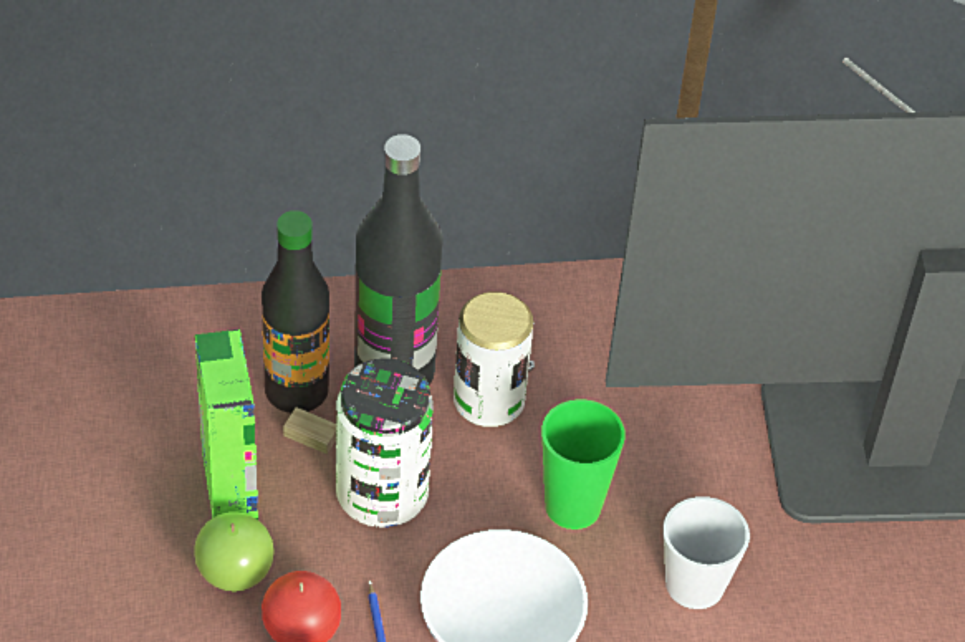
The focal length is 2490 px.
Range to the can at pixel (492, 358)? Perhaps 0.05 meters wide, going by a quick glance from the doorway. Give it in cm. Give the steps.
Actual span ≈ 6.3 cm
Opposite edges: (457, 356), (528, 362)
Apparent span = sqrt((528 - 457)^2 + (362 - 356)^2) = 71 px
Distance from the camera = focal length * actual span / apparent span = 2490 * 6.3 / 71 = 220.9 cm
